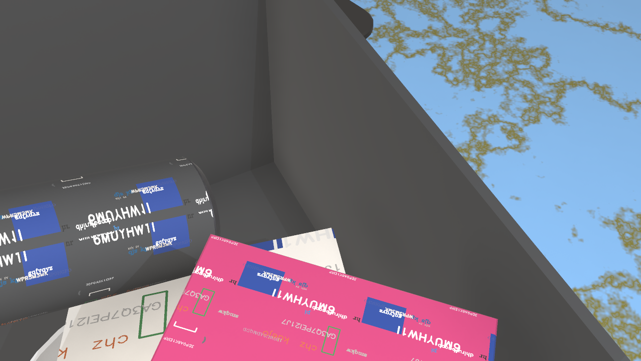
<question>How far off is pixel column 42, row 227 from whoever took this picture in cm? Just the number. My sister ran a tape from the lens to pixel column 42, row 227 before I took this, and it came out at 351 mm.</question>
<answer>35.1</answer>
